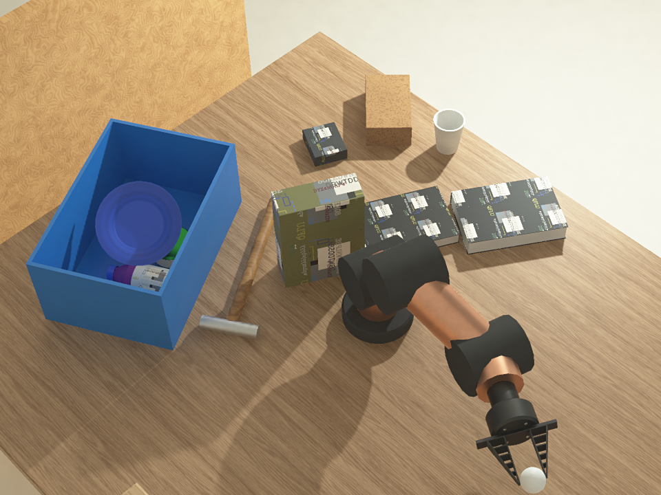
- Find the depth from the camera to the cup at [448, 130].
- approx. 243cm
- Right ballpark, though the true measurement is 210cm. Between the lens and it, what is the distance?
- 210cm
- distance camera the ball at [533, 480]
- approx. 156cm
